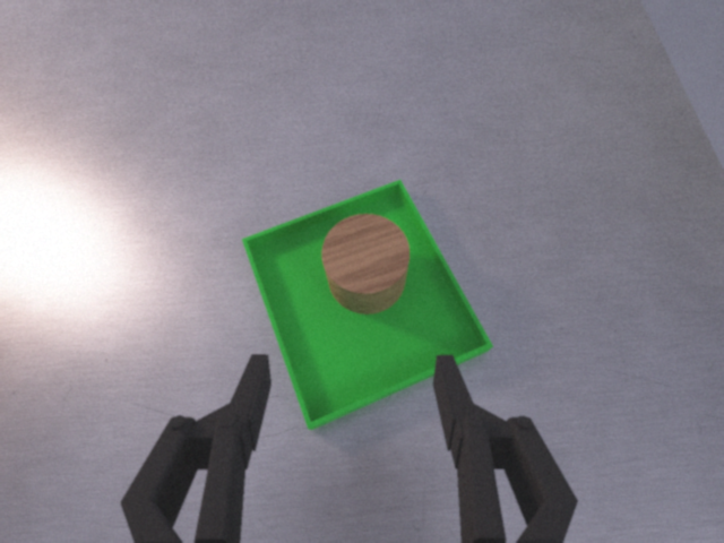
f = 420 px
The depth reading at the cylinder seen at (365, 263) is 0.271 m.
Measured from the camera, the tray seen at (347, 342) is 0.296 m away.
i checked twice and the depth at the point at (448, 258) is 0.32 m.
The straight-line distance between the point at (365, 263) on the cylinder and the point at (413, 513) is 0.154 m.
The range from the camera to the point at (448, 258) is 0.32 m.
